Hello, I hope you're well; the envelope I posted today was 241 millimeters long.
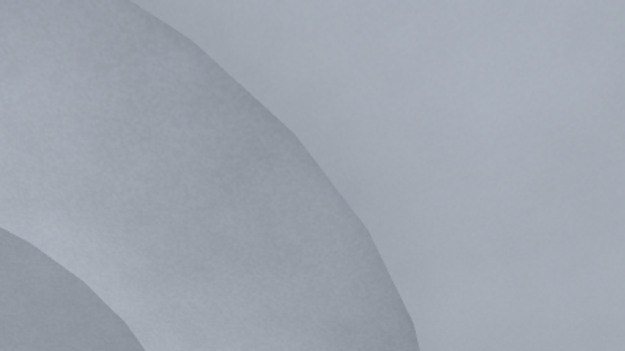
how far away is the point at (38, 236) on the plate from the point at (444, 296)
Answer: 83 millimeters.
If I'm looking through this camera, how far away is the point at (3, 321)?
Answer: 144 millimeters.
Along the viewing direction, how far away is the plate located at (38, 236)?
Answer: 136 millimeters.
